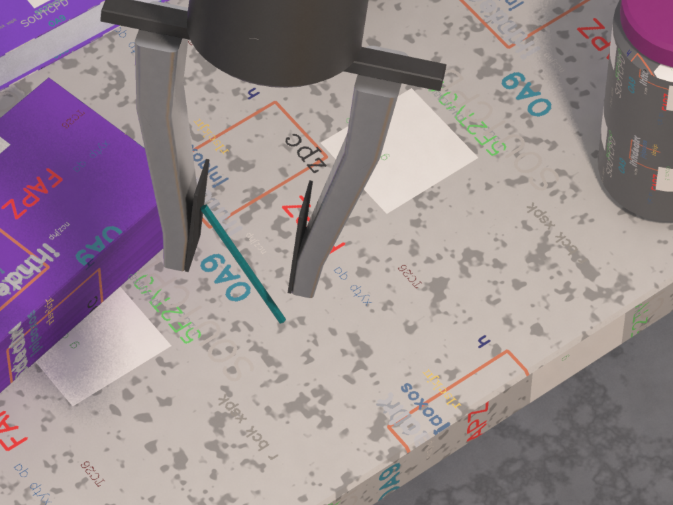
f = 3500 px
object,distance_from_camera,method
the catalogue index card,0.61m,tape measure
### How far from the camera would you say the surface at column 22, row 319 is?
1.58m.

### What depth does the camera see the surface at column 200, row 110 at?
1.7m.

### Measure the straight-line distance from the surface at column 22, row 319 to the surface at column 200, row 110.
0.17m.

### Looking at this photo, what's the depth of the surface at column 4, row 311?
1.59m.

